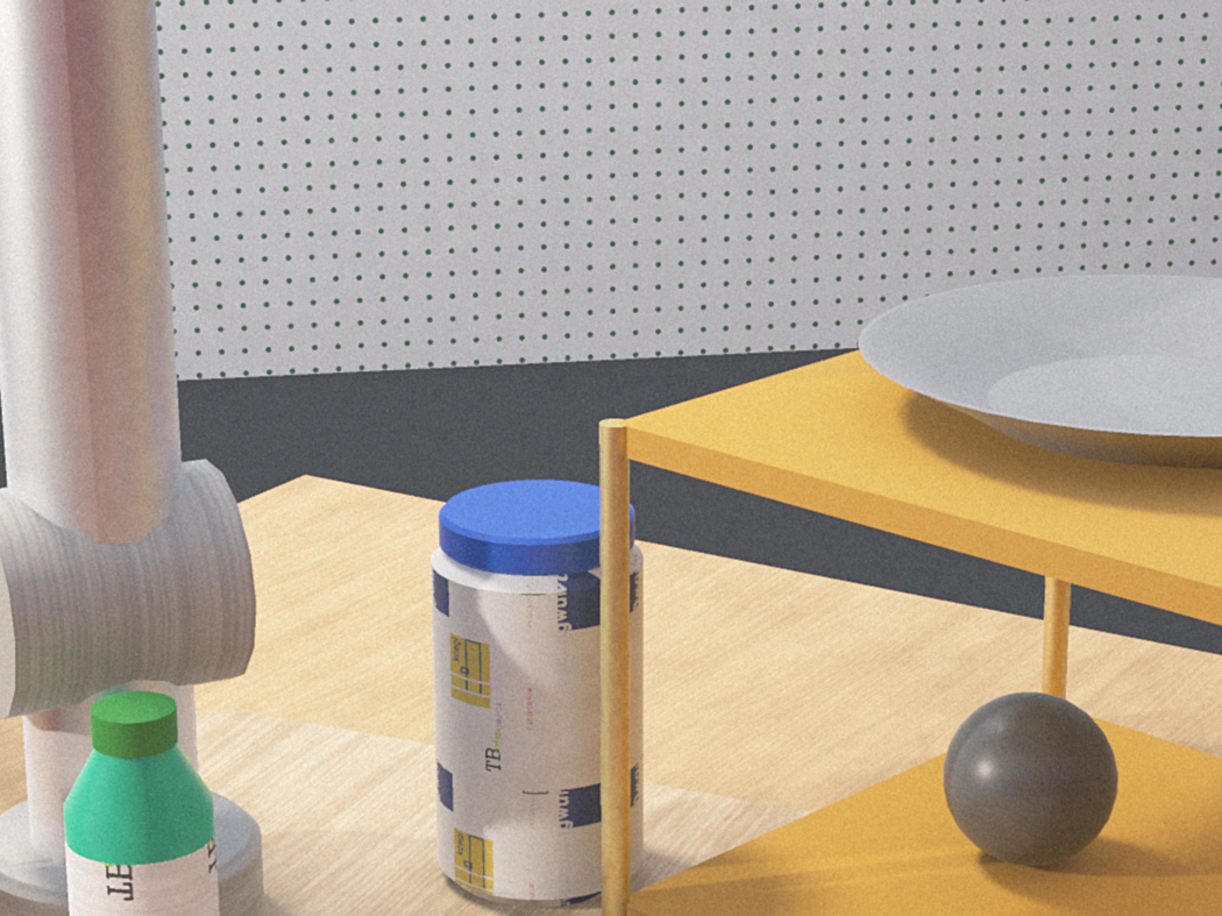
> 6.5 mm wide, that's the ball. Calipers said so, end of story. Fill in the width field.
I think there's been a mix-up: it looks like 6.5 cm, not 6.5 mm.
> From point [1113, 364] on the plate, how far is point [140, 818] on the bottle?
40.1 cm
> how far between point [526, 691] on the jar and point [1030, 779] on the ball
19.2 cm
